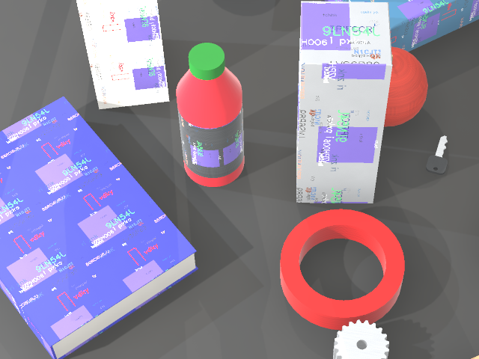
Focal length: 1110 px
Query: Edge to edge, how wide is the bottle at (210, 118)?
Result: Around 55 mm
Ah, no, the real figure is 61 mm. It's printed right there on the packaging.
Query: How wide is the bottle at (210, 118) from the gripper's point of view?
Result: 61 mm
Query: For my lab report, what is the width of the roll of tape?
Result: Around 120 mm
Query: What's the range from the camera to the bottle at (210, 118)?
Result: Around 1063 mm
